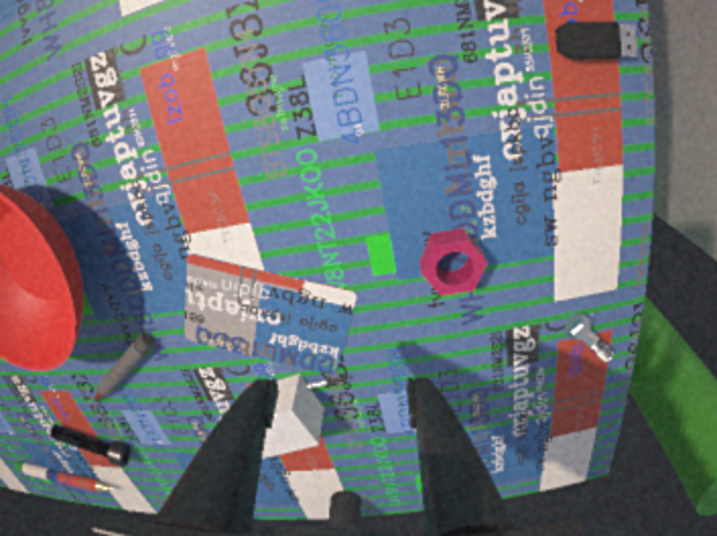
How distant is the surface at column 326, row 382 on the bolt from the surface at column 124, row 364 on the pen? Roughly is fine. 12 centimeters
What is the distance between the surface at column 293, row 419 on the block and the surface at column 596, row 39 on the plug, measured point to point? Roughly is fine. 23 centimeters
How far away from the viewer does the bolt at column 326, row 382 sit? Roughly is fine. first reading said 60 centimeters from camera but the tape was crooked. 24 centimeters
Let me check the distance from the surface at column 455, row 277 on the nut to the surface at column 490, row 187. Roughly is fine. 4 centimeters
